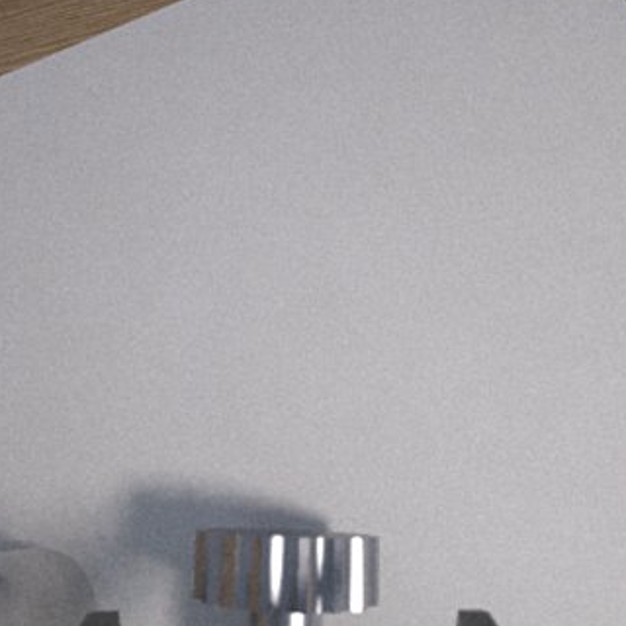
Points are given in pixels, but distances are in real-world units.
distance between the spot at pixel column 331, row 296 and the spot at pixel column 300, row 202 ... 37 mm
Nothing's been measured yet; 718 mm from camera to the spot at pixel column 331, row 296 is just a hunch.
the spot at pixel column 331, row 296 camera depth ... 190 mm
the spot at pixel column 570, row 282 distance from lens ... 190 mm
